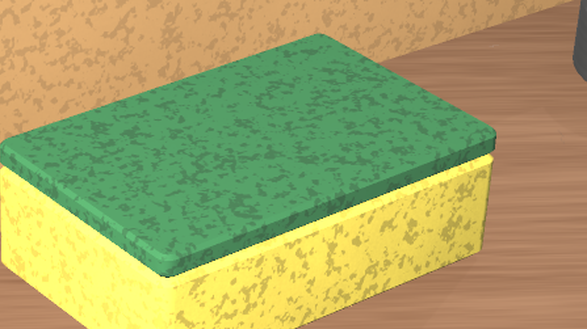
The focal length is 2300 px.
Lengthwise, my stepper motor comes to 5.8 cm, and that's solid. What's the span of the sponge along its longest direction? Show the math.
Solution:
Depth ≈ 55.6 cm
Edges: (26, 280), (486, 124)
Size in pixels = sqrt((486 - 26)^2 + (280 - 124)^2) = 486 px
Actual size = depth * size in pixels / focal length = 55.6 * 486 / 2300 = 11.7 cm
